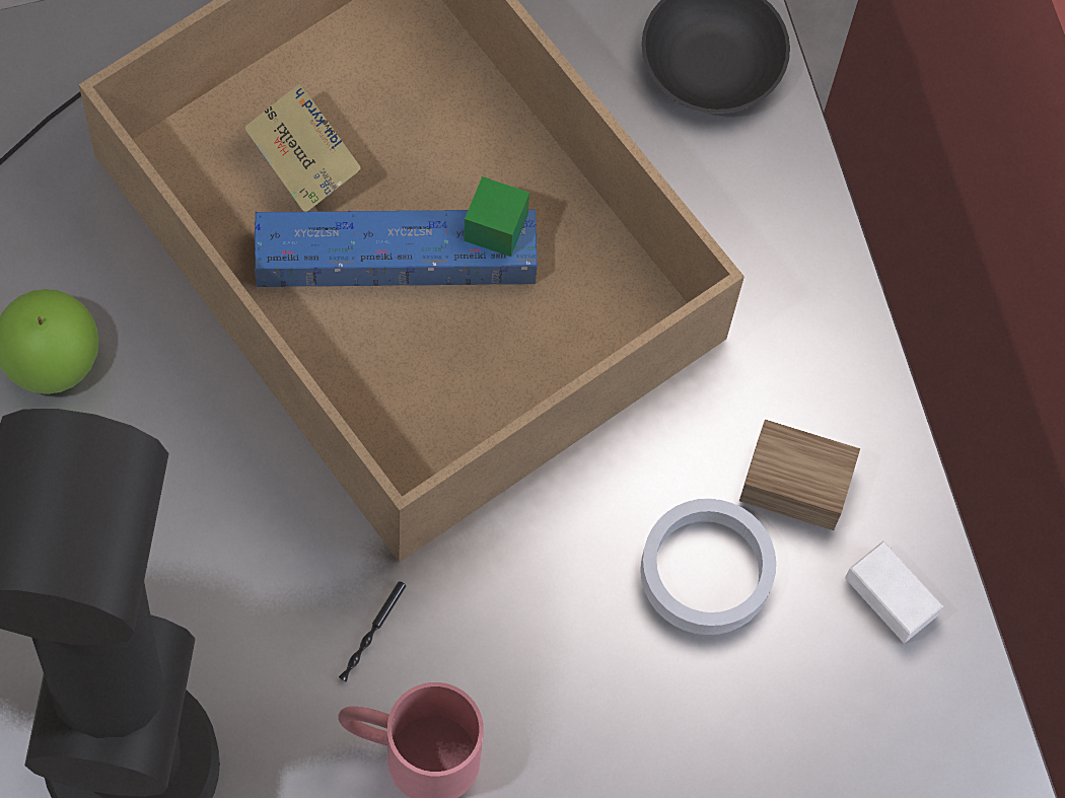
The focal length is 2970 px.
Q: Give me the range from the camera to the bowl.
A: 2.29 metres.
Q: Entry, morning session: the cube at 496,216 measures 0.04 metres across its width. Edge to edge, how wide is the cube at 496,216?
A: 0.04 metres.
